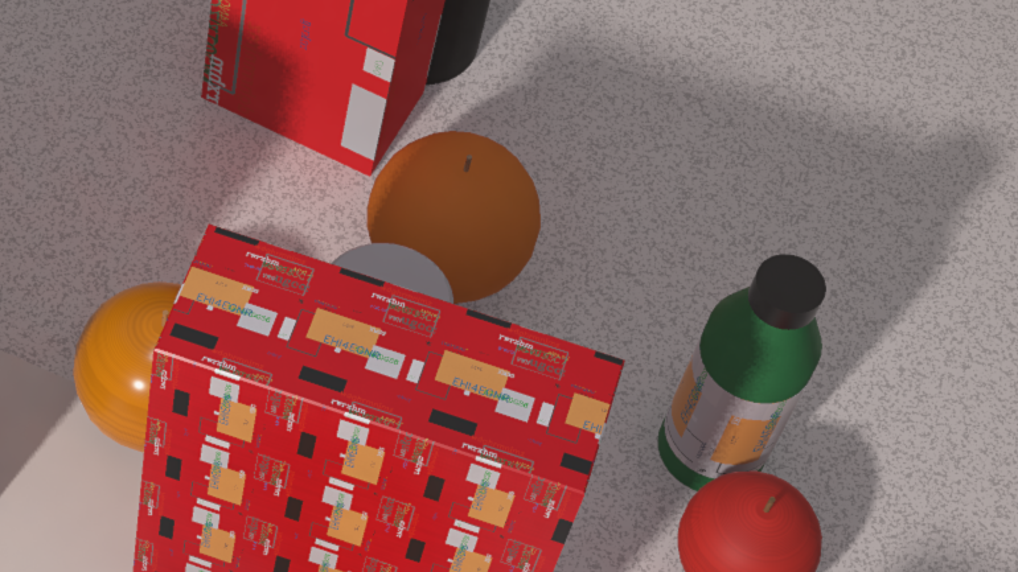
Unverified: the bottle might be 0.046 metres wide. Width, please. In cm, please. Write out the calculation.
Distance from the camera ≈ 105.6 cm
Endpoints: (695, 347), (798, 399)
Span in the image = √((798 - 695)² + (399 - 347)²) = 115 px
Focal length ≈ 2420 px
Real span = distance from the camera × span in the image / focal length = 105.6 × 115 / 2420 = 5.0 cm
